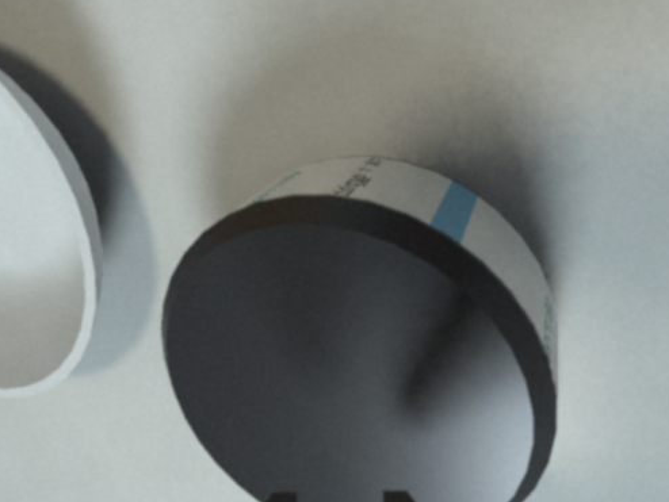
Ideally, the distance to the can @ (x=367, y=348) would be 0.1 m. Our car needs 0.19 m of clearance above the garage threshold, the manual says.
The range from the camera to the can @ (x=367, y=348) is 0.11 m.
